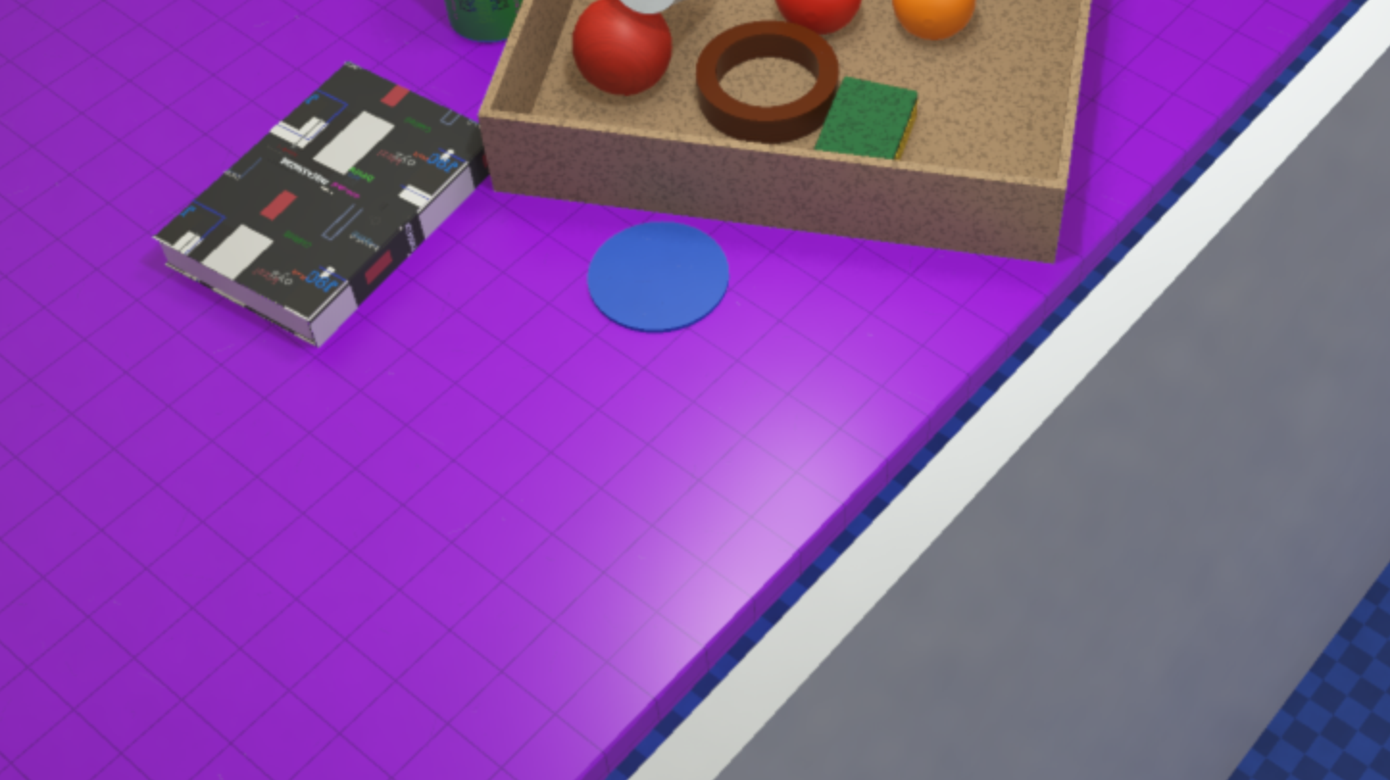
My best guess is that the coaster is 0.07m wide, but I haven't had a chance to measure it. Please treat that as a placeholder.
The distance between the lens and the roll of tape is 1.36m.
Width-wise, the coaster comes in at 0.09m.
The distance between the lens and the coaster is 1.24m.
